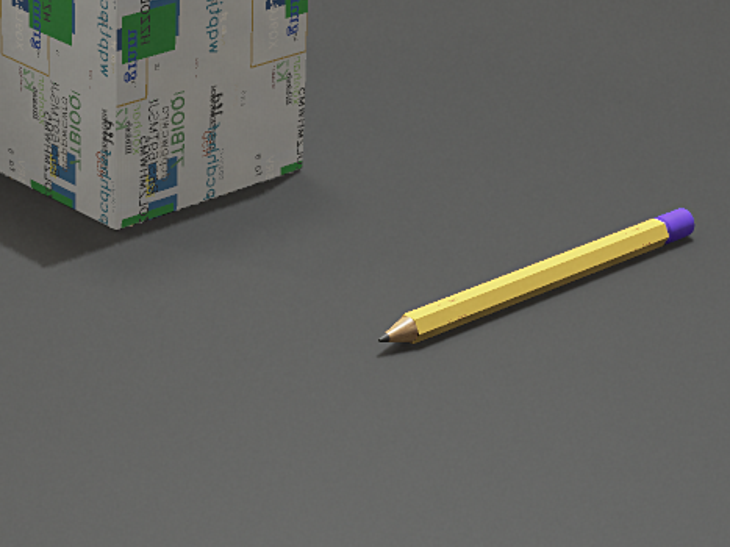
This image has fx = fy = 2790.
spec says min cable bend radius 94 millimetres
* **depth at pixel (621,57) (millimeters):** 845
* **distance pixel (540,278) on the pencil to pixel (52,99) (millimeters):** 135
